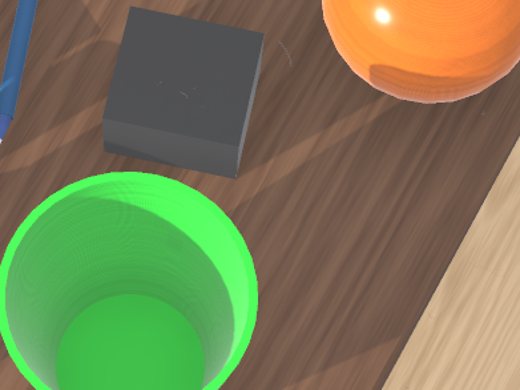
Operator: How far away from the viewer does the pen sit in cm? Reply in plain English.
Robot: Along the camera's viewing axis, the pen is 85.2 cm out.
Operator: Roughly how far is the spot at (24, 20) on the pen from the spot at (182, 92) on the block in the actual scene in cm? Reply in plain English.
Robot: Taking depth into account, the spot at (24, 20) on the pen and the spot at (182, 92) on the block are 7.9 cm apart.
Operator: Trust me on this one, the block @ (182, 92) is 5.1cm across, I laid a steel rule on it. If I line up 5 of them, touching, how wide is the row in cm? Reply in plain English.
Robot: That would be 25.5 cm.
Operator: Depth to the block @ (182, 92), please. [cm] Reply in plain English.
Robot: The distance from the camera to the block @ (182, 92) is 78.2 cm.
